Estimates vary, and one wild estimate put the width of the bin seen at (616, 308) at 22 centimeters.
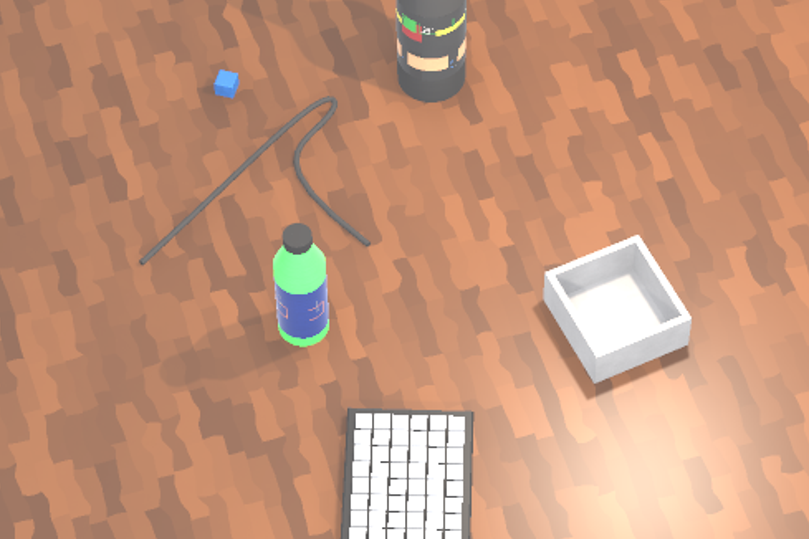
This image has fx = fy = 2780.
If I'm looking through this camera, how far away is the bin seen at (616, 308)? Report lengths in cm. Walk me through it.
Actual size ≈ 11.9 cm
Edges: (564, 330), (669, 286)
Size in the image = √((669 - 564)² + (330 - 286)²) = 114 px
Distance = focal length · actual size / size in the image = 2780 · 11.9 / 114 = 290.2 cm
